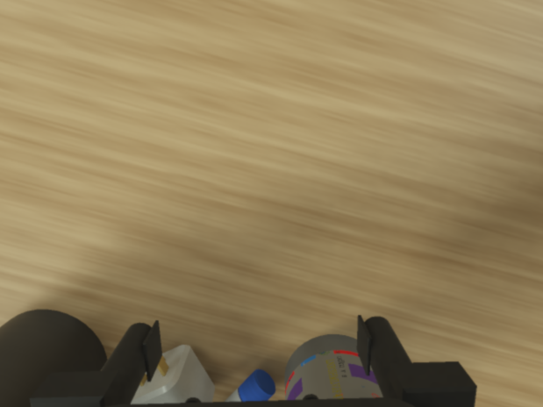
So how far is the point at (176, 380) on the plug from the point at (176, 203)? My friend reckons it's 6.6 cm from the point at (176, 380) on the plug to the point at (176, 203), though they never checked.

8.6 cm

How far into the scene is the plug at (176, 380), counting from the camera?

17.9 cm

